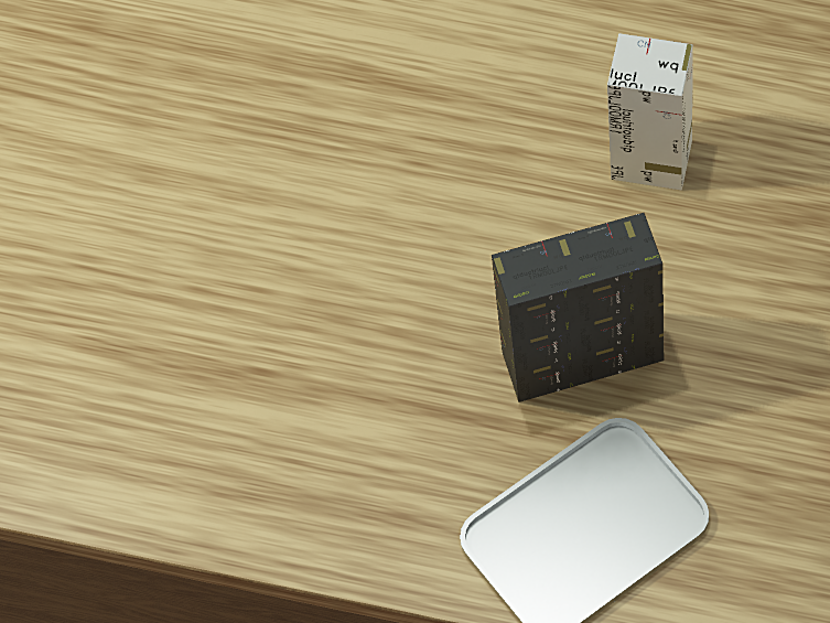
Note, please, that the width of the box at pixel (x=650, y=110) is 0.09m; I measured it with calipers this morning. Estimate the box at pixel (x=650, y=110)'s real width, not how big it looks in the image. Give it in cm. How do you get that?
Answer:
Real size ≈ 9.0 cm (your figure)
So the width is 9.0 cm.
